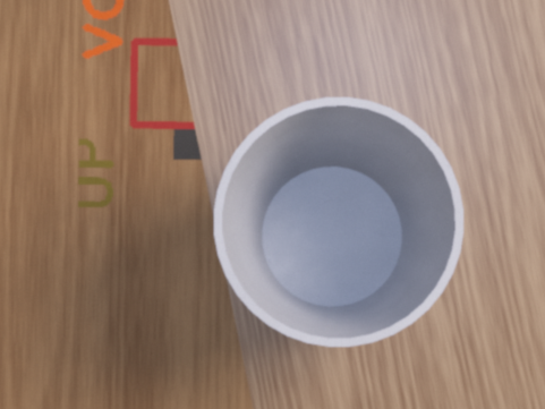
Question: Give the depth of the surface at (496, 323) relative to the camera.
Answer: about 884 millimeters

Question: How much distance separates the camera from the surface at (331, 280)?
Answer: about 881 millimeters

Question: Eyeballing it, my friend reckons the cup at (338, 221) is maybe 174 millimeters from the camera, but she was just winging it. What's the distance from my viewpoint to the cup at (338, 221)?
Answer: about 883 millimeters

